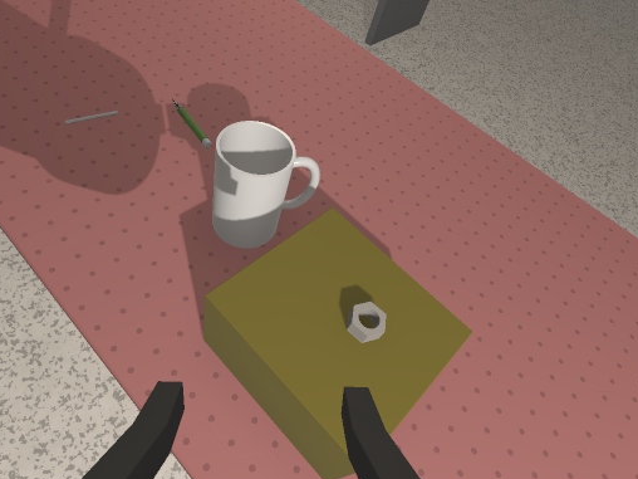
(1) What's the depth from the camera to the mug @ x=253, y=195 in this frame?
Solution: 37.4 centimetres
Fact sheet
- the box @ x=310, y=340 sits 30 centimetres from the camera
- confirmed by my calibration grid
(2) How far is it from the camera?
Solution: 30 centimetres
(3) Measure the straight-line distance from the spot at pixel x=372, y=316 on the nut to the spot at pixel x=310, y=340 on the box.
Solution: 5.3 centimetres
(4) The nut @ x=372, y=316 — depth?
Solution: 31.8 centimetres
